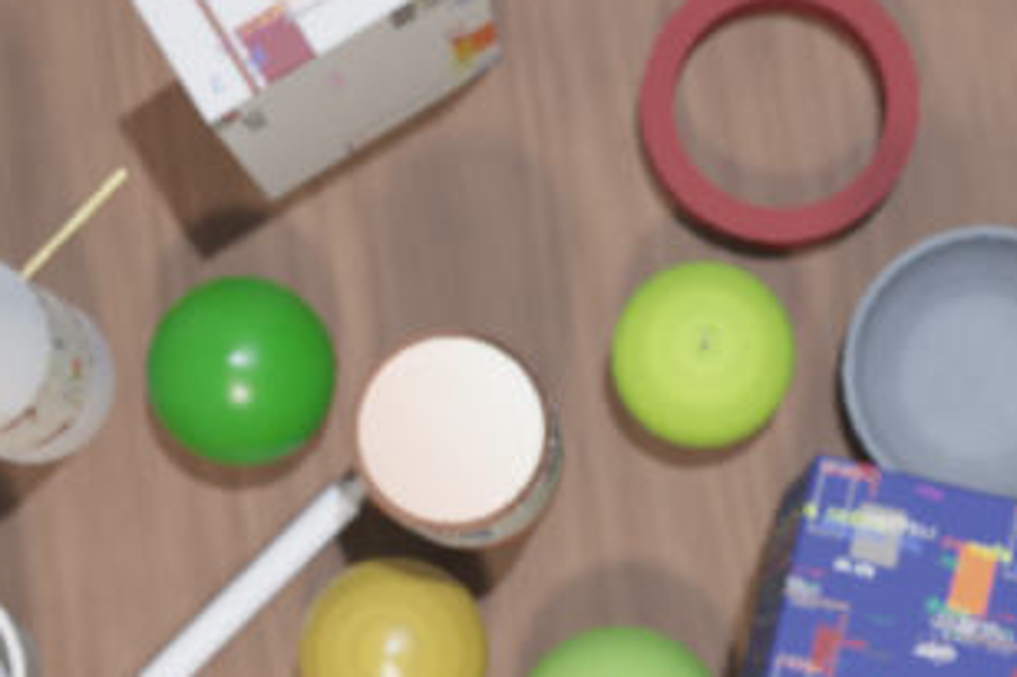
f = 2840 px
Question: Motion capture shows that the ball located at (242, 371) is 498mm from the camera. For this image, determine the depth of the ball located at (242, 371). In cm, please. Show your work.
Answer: Depth = 49.8 cm (from the question)
No estimate is needed, so the answer is 49.8 cm.
